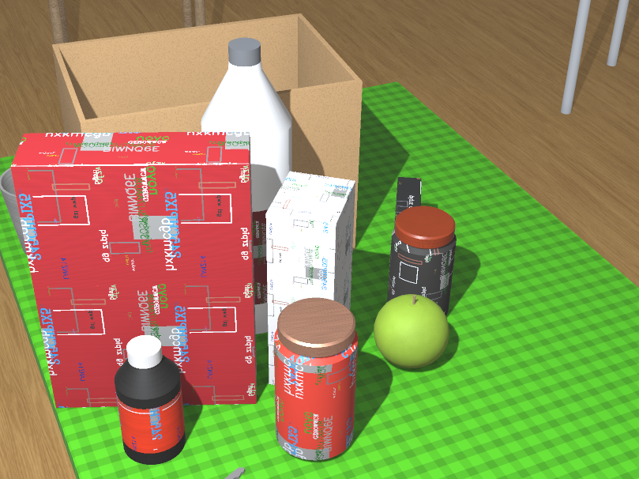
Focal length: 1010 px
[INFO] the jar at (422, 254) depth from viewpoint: 102.8 centimeters.
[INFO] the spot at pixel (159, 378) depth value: 87.5 centimeters.
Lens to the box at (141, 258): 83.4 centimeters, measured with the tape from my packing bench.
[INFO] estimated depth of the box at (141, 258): 83.4 centimeters.
